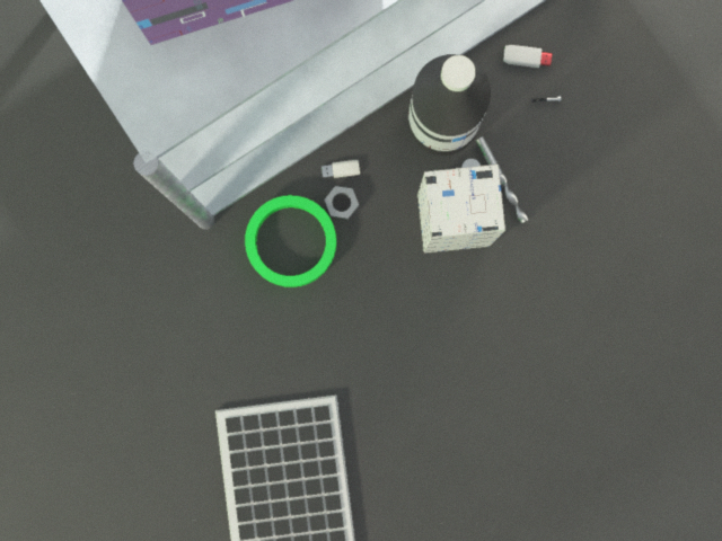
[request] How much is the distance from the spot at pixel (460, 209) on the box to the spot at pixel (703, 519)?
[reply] Just about 0.46 metres.
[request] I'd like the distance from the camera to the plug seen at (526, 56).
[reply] Depth: 1.83 metres.
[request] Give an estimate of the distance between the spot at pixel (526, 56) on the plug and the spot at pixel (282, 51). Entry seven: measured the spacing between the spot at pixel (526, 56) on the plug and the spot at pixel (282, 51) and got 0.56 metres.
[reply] I get 0.56 metres.
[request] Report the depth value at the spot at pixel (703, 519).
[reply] The camera is 1.81 metres from the spot at pixel (703, 519).
